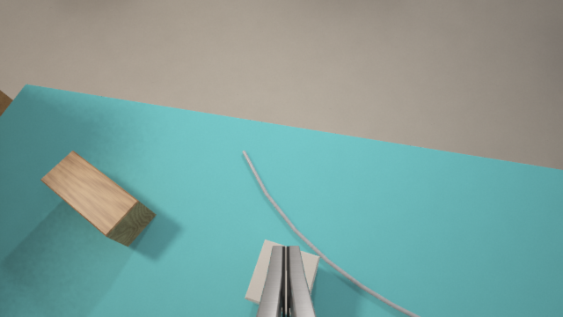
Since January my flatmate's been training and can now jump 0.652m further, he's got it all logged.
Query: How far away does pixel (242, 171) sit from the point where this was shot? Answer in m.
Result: Around 0.354m.
